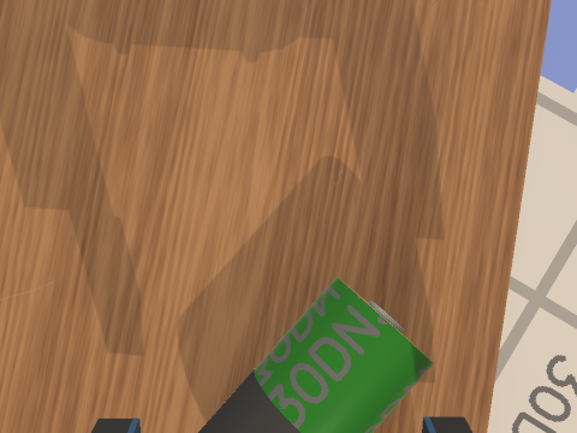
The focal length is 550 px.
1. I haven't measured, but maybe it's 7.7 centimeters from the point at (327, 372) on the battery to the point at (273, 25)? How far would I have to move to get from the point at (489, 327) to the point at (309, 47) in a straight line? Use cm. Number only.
9.9
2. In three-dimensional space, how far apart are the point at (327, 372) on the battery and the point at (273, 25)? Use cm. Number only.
10.5
